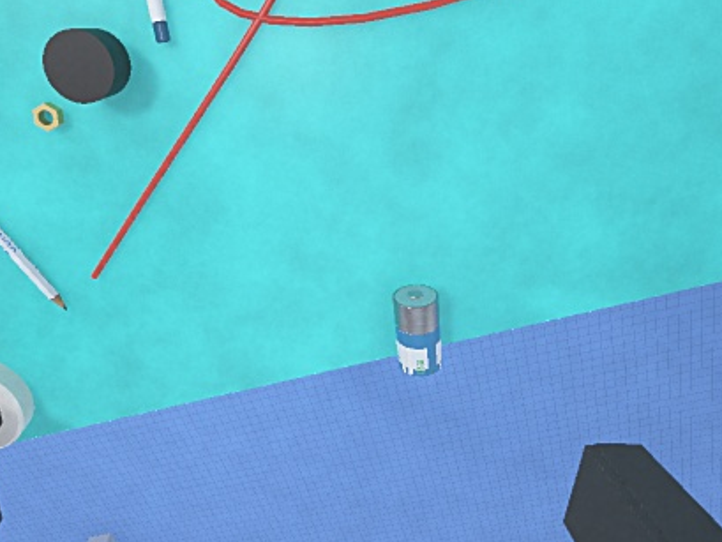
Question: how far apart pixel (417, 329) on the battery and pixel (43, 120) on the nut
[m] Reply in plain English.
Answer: In the real scene, pixel (417, 329) on the battery and pixel (43, 120) on the nut are separated by 0.297 metres, point to point.

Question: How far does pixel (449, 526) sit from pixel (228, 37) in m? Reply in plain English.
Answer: From pixel (228, 37) to pixel (449, 526) it is 1.486 metres.

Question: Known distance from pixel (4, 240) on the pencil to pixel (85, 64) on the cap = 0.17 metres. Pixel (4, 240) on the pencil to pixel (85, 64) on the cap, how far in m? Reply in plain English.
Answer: Measured in 3D, the distance from pixel (4, 240) on the pencil to pixel (85, 64) on the cap is 0.17 metres.

